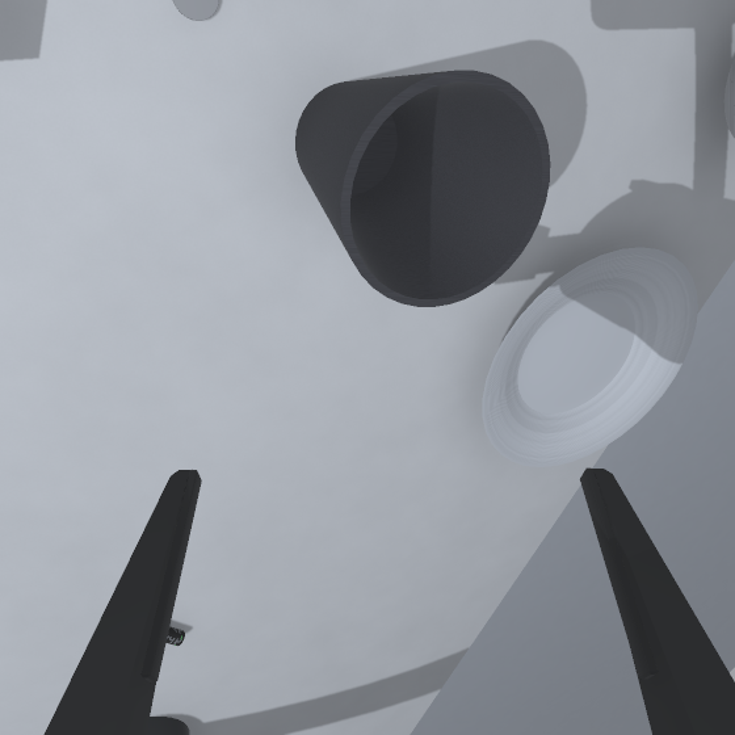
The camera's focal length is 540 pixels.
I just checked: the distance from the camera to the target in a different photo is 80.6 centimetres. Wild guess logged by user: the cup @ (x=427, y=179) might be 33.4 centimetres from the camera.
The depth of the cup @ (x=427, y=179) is 24.2 centimetres.
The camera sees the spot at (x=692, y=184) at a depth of 34.5 centimetres.
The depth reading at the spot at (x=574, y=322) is 36.6 centimetres.
